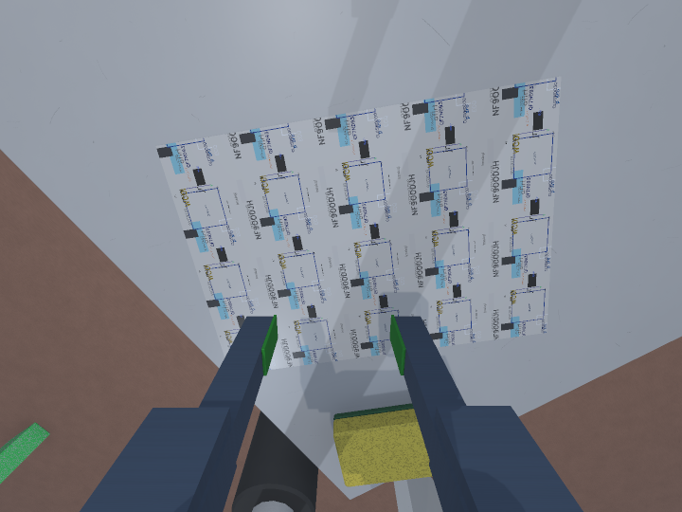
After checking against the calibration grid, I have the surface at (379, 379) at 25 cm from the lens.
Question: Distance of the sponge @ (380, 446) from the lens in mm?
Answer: 245 mm

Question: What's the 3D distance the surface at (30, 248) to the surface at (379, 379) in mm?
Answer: 1103 mm

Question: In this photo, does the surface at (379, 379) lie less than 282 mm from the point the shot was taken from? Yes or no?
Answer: yes

